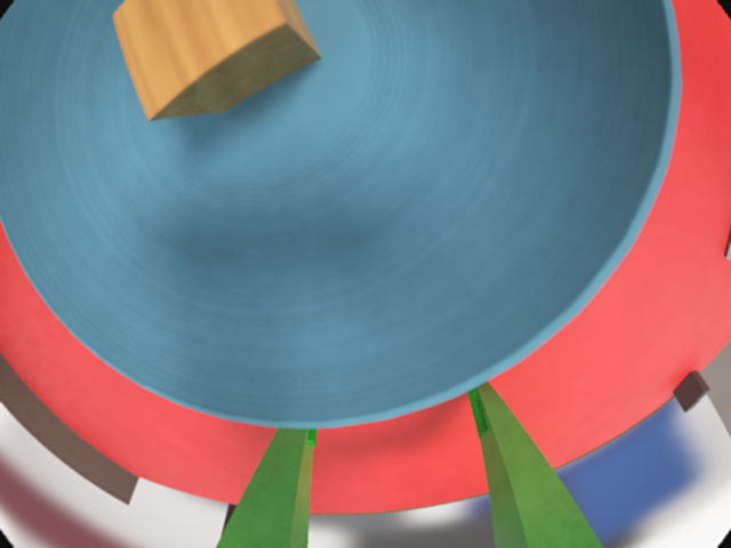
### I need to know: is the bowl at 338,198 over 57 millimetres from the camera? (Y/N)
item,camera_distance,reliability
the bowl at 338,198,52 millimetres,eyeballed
Y.

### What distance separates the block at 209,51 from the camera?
About 28 millimetres.

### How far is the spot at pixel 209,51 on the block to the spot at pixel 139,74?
About 16 millimetres.

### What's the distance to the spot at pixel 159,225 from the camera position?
About 65 millimetres.

